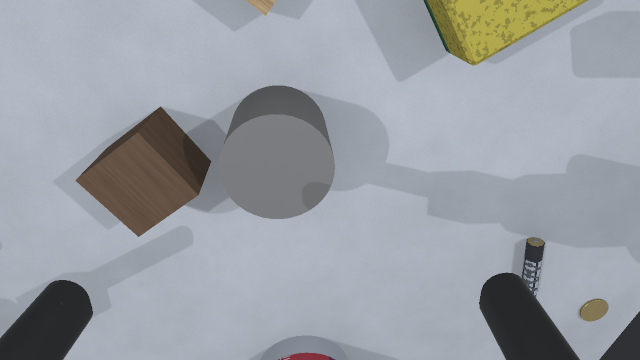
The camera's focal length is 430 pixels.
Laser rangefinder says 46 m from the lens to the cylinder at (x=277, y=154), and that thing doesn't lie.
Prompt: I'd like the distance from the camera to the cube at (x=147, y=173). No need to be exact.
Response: 0.2 m

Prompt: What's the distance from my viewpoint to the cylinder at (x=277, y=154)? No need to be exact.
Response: That 46 m doesn't fit this picture. I'd estimate 0.19 m.

